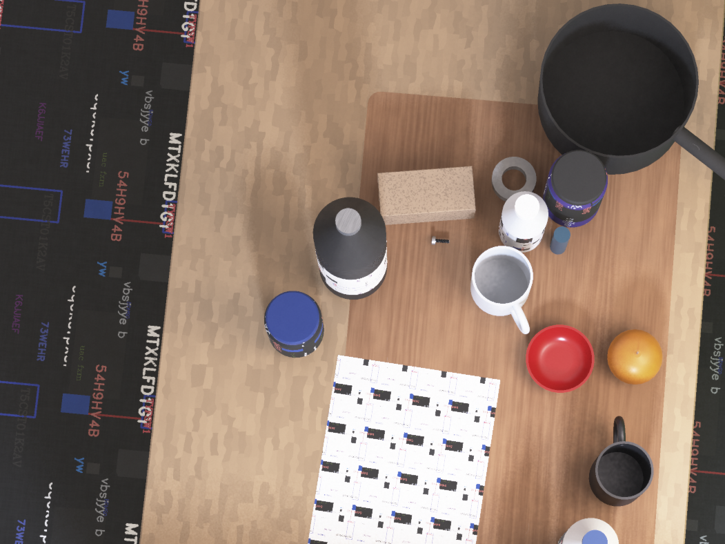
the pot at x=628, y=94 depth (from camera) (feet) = 11
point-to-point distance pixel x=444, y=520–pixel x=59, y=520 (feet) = 3
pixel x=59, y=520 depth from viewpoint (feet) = 13
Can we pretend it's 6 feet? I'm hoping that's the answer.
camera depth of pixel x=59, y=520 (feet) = 13
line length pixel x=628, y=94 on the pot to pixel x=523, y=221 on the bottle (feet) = 1
